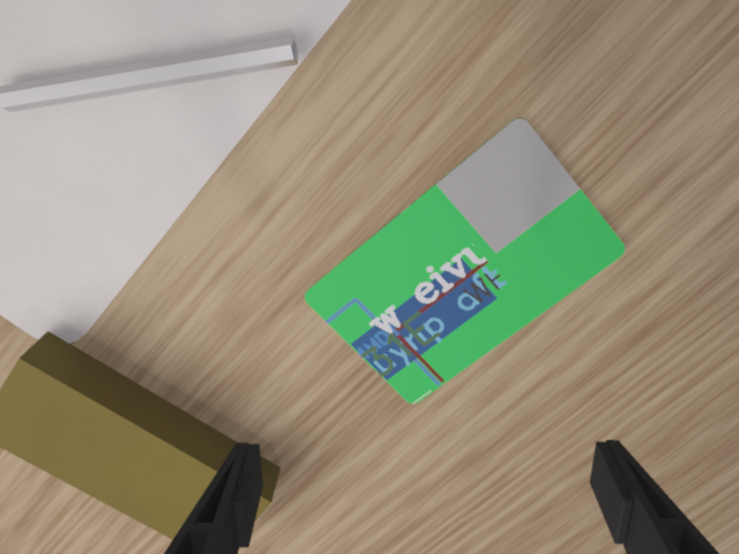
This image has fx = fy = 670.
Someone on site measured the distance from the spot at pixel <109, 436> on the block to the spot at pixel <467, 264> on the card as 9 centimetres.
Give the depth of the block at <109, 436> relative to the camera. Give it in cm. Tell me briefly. 15 centimetres.
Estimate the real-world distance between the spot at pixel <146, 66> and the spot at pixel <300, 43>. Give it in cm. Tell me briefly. It comes to 3 centimetres.
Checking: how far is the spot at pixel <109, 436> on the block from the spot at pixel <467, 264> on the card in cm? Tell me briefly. It's 9 centimetres.
